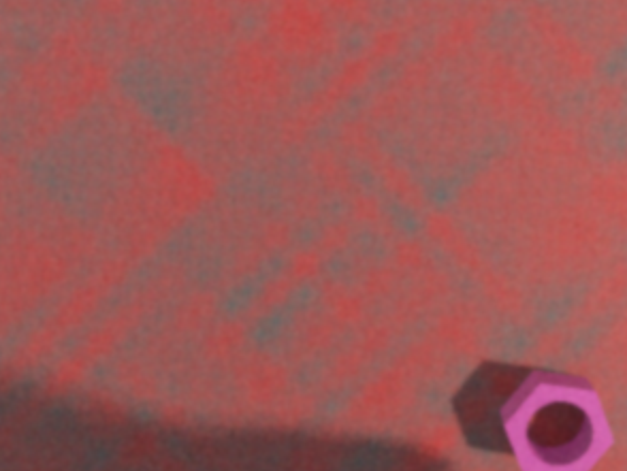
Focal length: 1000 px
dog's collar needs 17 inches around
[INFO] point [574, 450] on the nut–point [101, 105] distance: 2 inches
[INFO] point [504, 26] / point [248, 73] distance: 1 inch
